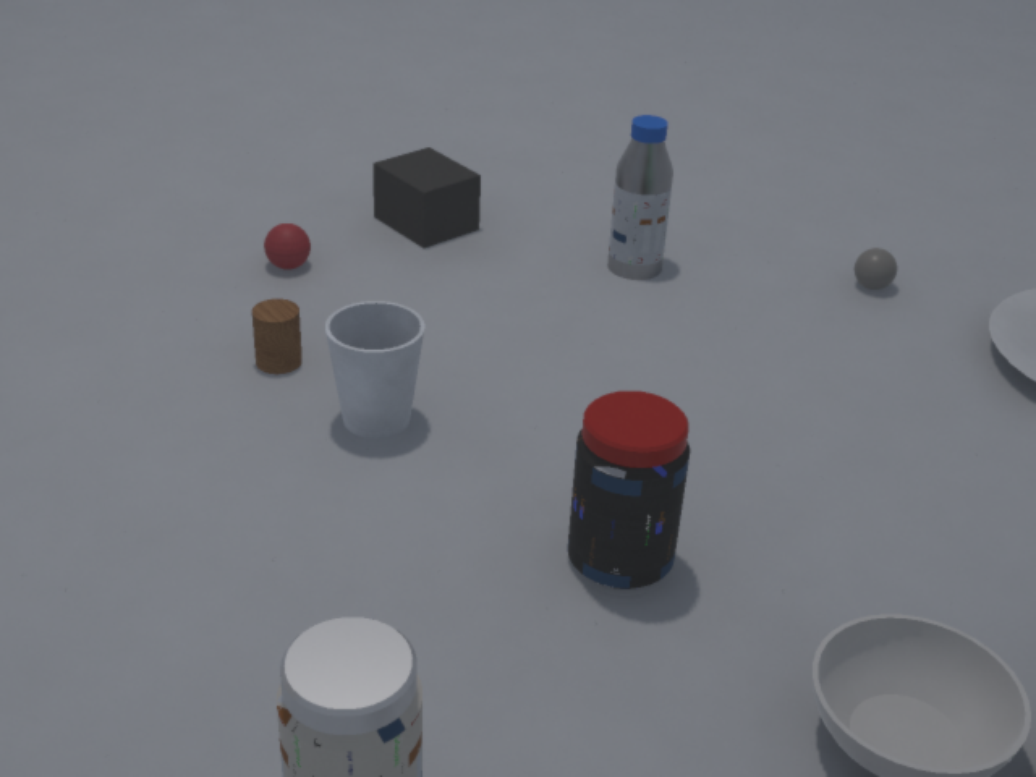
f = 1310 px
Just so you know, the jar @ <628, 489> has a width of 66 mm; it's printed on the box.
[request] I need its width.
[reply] 66 mm
